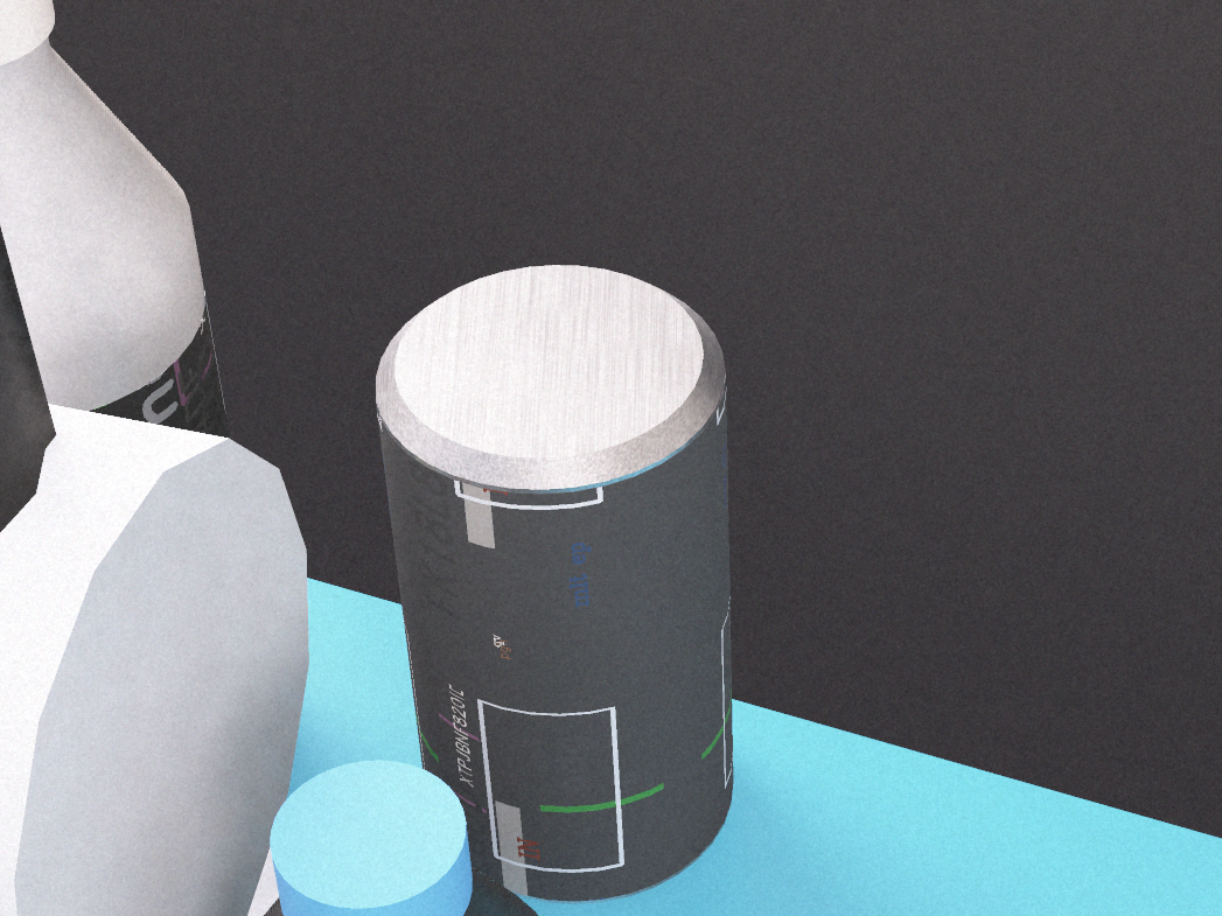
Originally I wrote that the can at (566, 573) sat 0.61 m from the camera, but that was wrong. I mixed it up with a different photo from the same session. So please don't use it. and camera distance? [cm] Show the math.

Real size ~ 6.4 cm
Opposite edges: (399, 587), (728, 581)
Size in the image = sqrt((728 - 399)**2 + (587 - 581)**2) = 329 px
Focal length ~ 2750 px
Depth = focal length * real size / size in the image = 2750 * 6.4 / 329 = 53.5 cm
